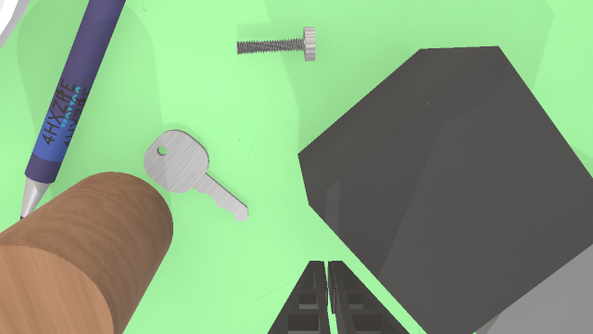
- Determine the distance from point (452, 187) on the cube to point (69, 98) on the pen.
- 0.133 meters
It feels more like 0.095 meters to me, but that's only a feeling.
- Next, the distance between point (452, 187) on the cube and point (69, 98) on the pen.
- 0.133 meters
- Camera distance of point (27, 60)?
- 0.166 meters
